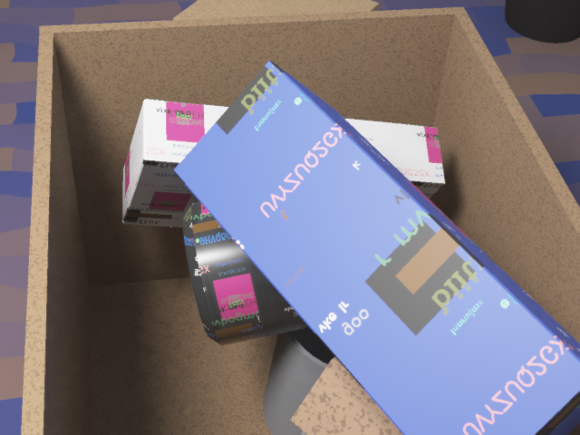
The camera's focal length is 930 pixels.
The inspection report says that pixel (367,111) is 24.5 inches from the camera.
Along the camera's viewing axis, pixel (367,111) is 24.5 inches out.
